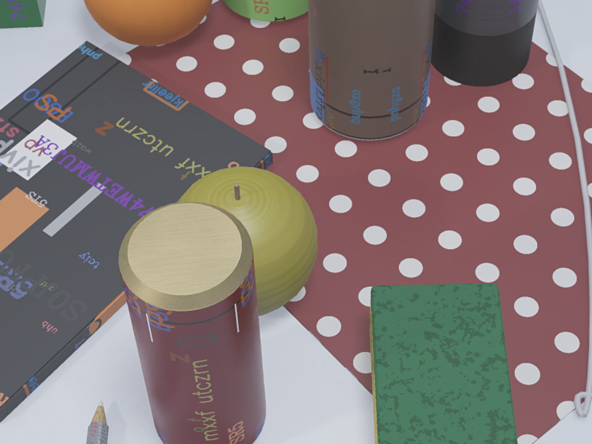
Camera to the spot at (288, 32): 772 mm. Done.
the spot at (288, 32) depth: 772 mm
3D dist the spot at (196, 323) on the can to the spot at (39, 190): 216 mm
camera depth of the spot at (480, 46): 716 mm
